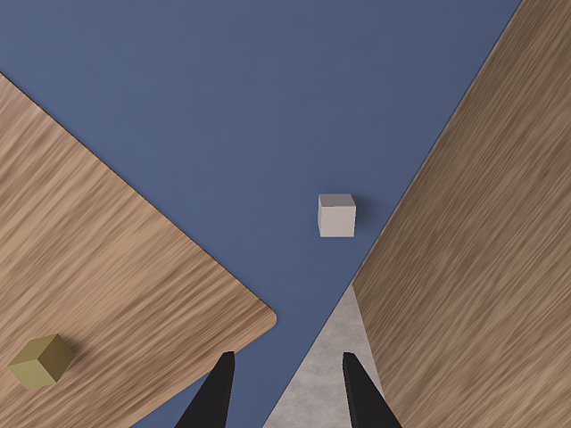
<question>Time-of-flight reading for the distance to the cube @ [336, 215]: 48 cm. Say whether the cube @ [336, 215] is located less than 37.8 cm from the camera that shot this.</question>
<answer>Nope</answer>
